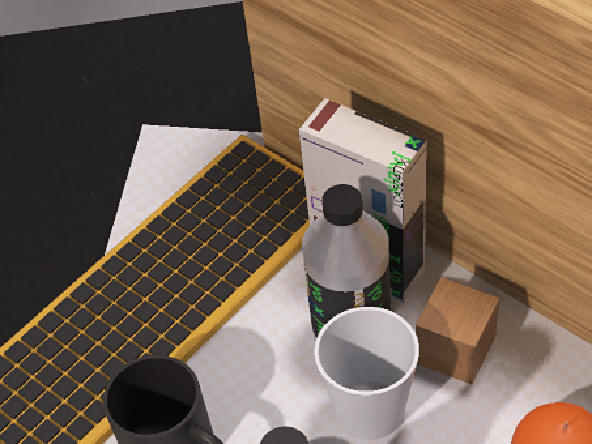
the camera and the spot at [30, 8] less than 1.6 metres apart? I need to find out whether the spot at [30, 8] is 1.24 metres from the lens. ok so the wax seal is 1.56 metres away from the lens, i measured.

No.

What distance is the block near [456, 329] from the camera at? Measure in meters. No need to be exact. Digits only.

0.95

